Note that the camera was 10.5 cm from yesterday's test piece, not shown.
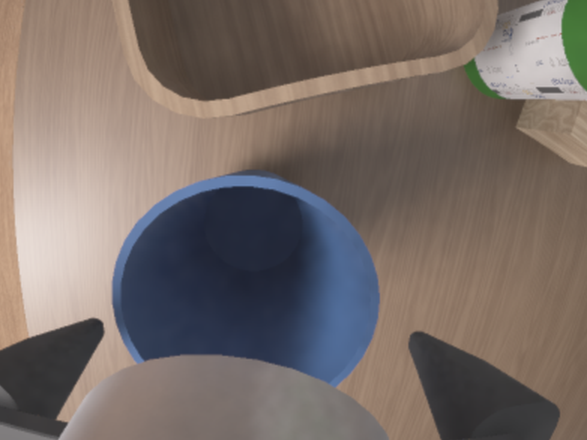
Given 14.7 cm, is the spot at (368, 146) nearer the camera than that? No.
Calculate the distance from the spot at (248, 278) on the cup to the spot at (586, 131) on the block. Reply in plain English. 19.5 cm
